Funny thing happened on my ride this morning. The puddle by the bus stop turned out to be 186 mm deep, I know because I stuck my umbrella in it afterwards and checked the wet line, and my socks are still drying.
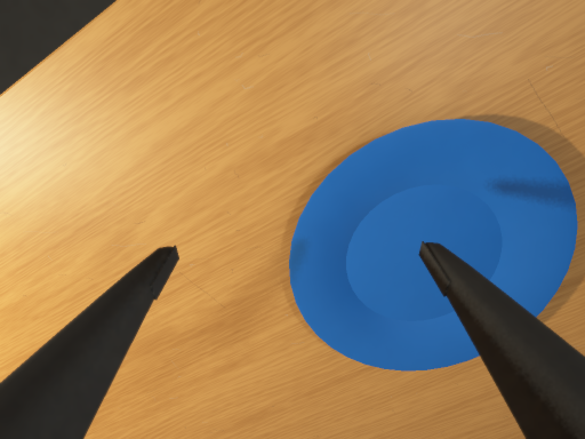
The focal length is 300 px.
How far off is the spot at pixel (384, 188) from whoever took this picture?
Depth: 222 mm.
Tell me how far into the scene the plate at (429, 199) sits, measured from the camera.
It's 229 mm away.
